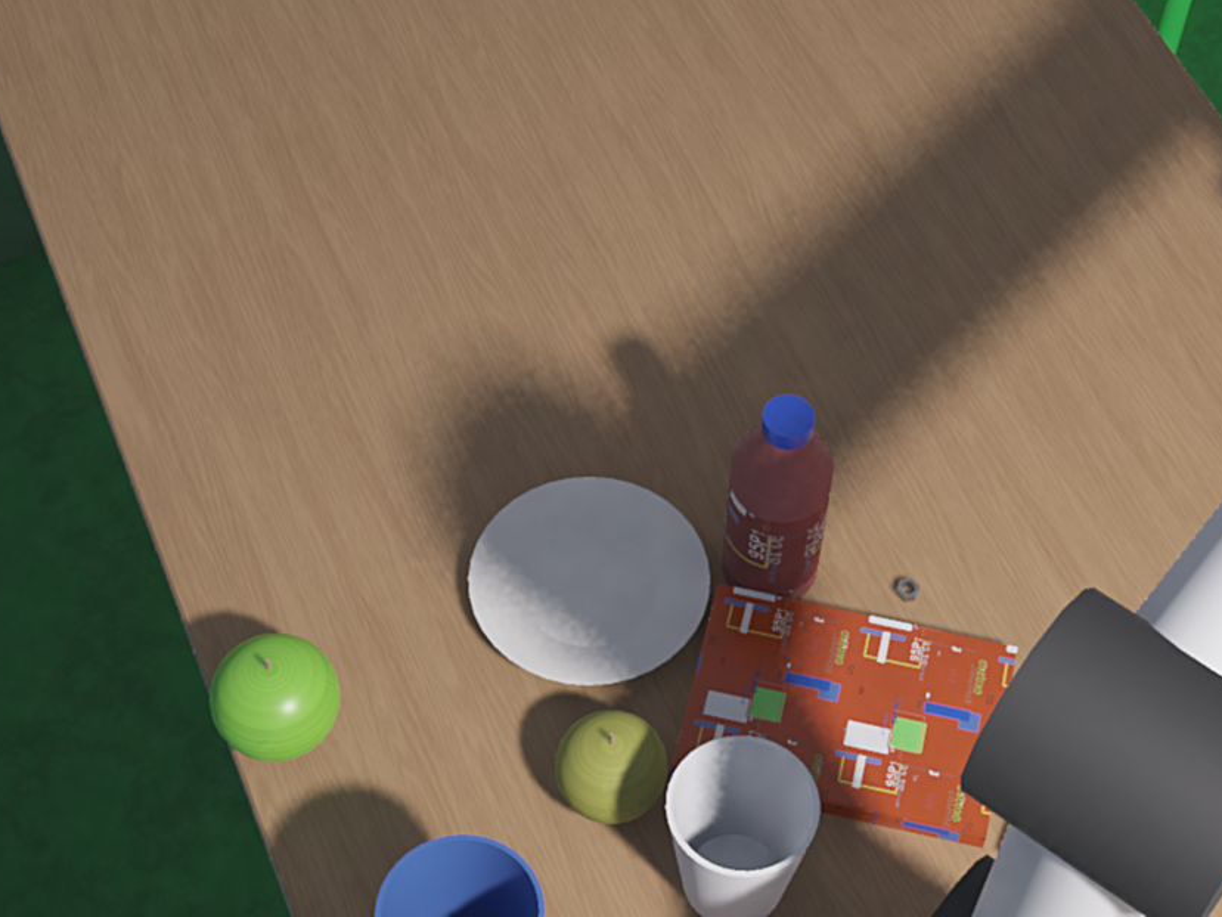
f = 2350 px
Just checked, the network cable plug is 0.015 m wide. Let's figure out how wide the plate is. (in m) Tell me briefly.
Approximately 0.15 m.
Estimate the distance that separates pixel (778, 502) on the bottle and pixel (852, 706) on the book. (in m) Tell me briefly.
approx 0.14 m
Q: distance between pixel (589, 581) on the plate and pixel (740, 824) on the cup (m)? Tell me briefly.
approx 0.19 m
